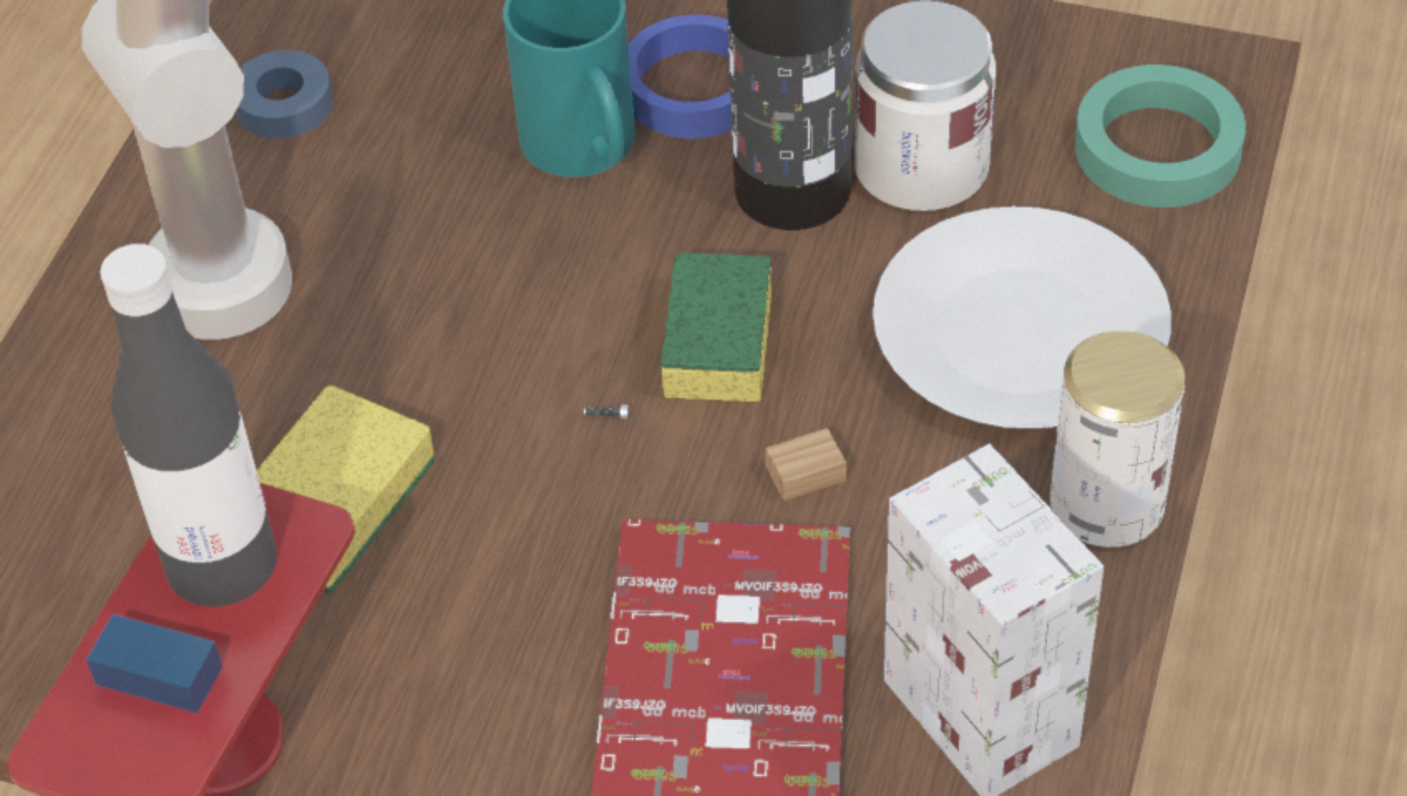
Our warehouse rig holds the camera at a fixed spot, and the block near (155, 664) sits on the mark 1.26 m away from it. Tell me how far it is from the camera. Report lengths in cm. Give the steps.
Depth = 126.0 cm (given)
Answer: 126.0 cm
